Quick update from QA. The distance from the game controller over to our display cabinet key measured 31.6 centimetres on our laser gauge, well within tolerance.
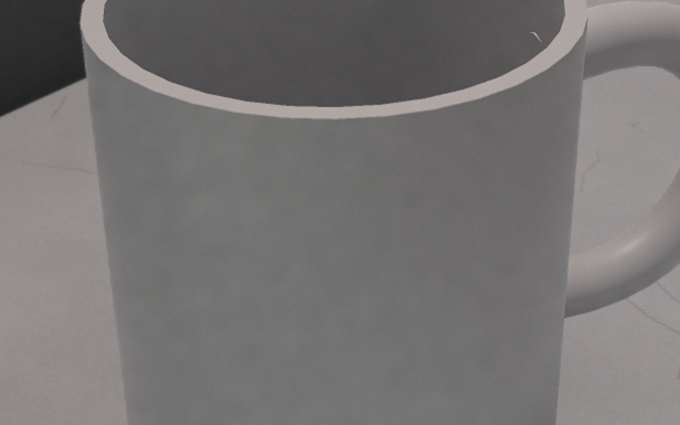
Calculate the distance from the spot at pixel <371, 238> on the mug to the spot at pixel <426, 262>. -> 0.8 centimetres
